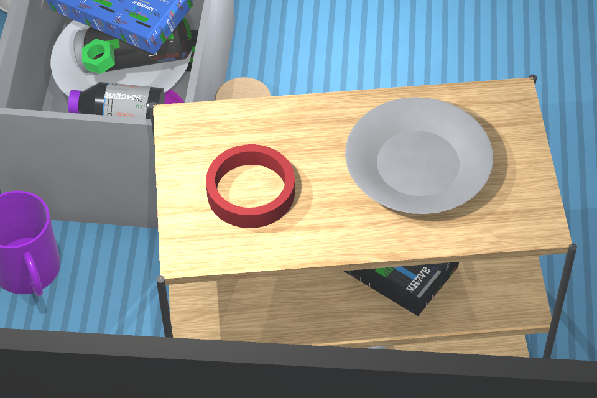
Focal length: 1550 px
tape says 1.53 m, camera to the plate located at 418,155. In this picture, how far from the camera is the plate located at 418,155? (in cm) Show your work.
Depth = 153.0 cm, as given
Answer: 153.0 cm
